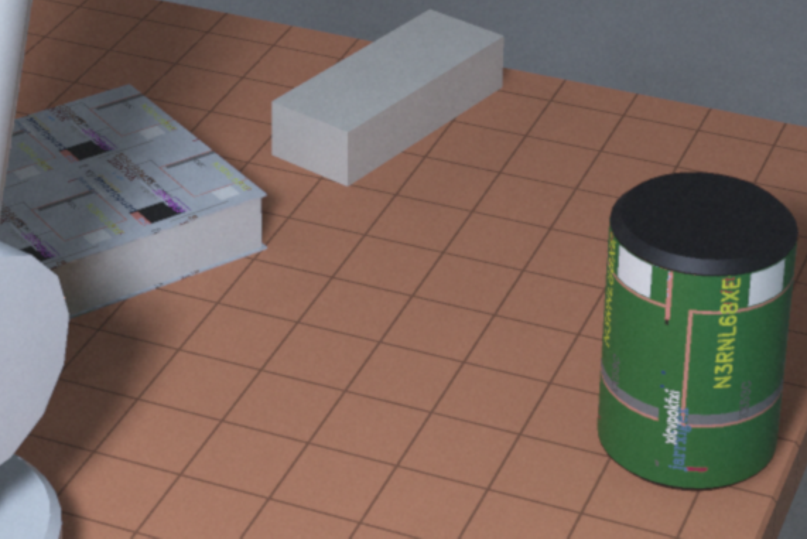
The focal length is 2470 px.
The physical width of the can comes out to 71 mm.
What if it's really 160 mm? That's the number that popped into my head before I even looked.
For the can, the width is 71 mm.
